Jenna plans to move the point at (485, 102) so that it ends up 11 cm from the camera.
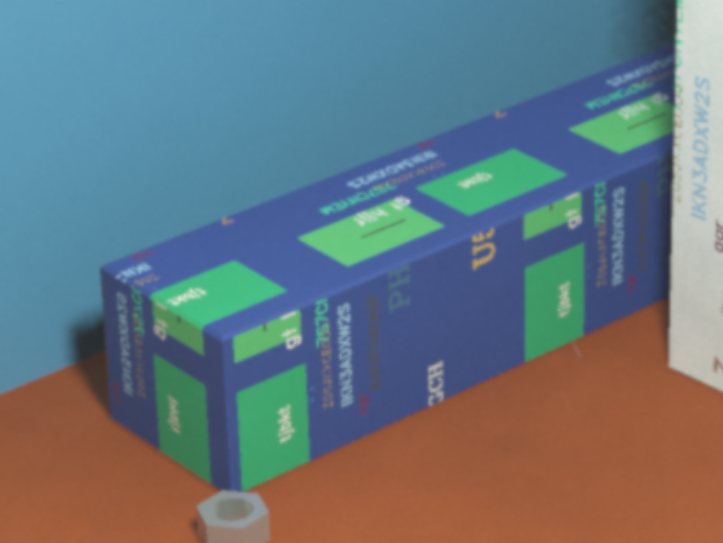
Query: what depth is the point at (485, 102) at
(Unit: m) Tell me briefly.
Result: 0.721m.
